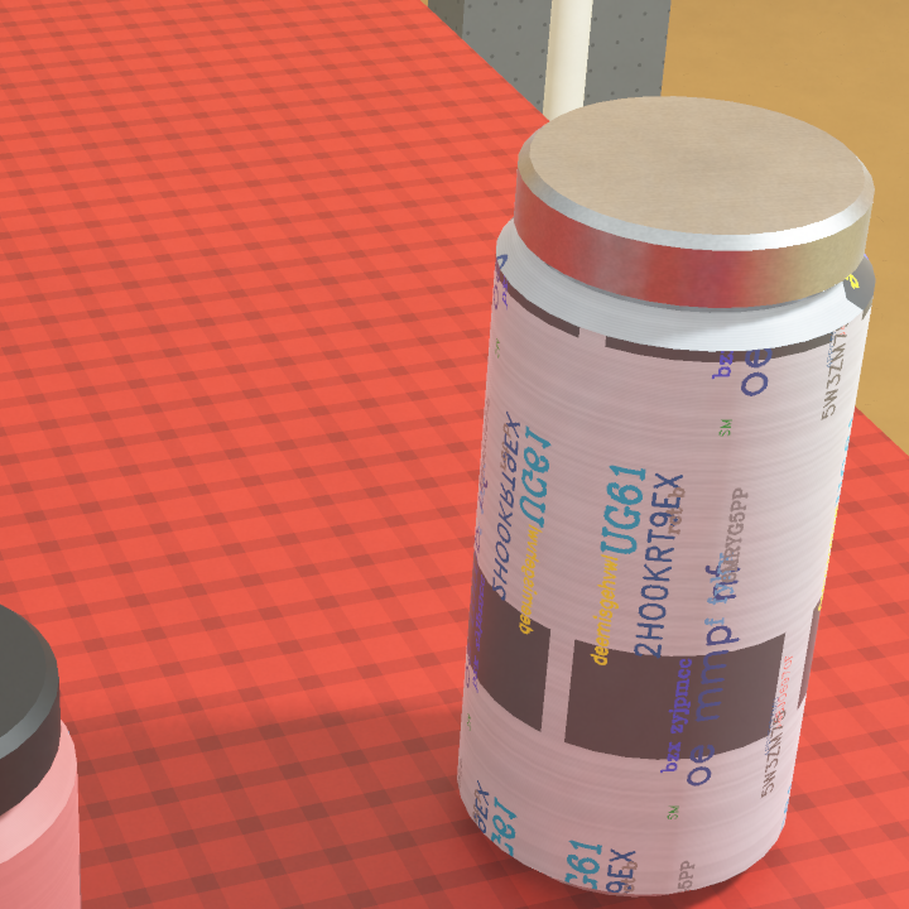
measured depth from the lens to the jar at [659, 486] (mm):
428
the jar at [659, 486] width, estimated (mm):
67
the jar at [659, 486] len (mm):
157
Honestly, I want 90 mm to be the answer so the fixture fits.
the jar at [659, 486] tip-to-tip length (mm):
157
